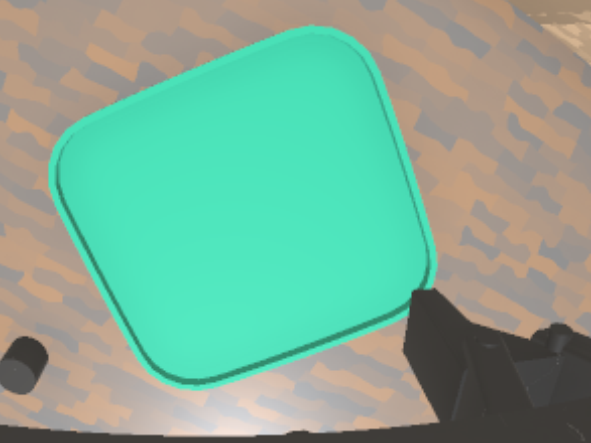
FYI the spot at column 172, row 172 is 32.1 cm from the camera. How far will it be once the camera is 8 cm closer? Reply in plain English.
That comes to 24.1 cm.
